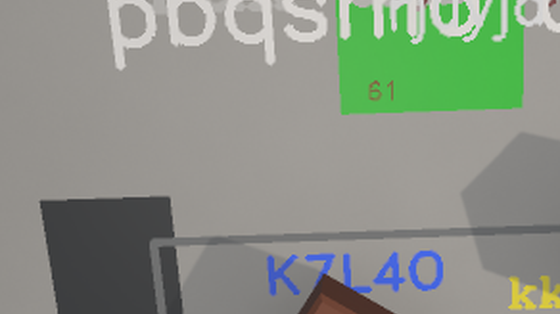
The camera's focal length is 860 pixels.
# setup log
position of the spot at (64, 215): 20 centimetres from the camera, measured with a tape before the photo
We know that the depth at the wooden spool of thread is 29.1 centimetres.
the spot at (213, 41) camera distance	18.7 centimetres
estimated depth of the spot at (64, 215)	20 centimetres
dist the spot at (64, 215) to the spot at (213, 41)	5.3 centimetres
